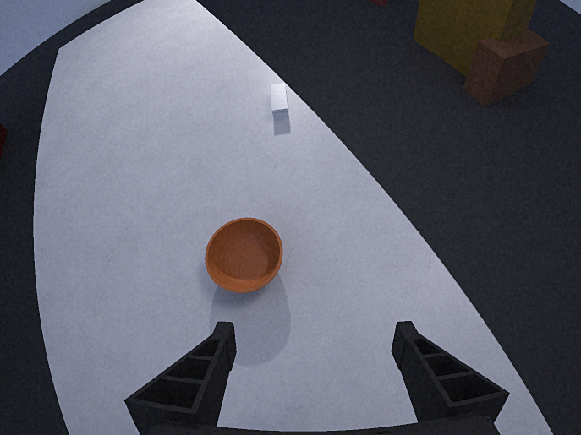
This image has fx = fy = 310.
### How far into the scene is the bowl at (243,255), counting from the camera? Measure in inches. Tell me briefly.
It's 13.3 inches away.

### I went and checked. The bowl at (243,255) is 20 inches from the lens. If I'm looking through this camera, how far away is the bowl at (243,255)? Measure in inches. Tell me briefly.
Depth: 20 inches.

